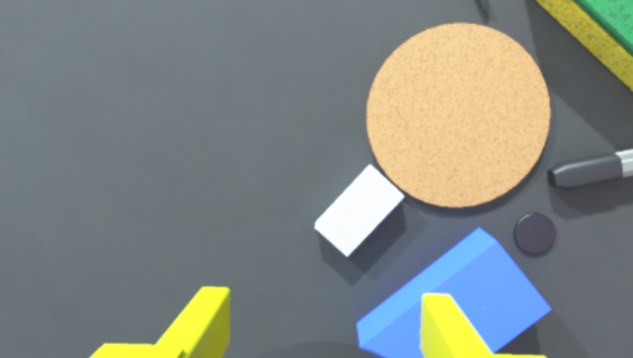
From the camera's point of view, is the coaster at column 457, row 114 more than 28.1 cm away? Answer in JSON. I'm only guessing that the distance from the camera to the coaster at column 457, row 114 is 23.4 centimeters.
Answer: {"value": false}
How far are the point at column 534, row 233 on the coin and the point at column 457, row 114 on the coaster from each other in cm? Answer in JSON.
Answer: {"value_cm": 7.7}
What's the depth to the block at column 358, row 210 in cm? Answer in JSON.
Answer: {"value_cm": 20.9}
